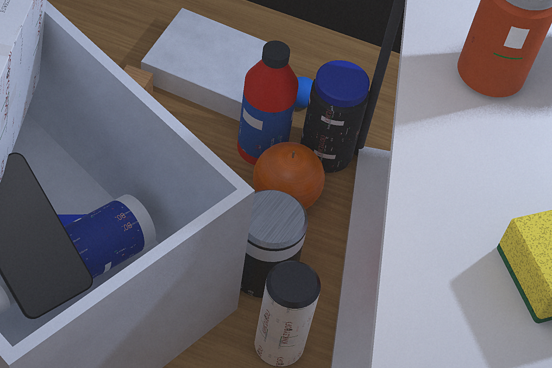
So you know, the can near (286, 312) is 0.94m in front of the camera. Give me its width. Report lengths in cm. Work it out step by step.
Depth = 94.0 cm (given)
Opposite edges: (261, 308), (312, 318)
Size in the image = √((312 - 261)² + (318 - 308)²) = 52 px
Focal length ≈ 960 px
Real size = depth · size in the image / focal length = 94.0 · 52 / 960 = 5.1 cm
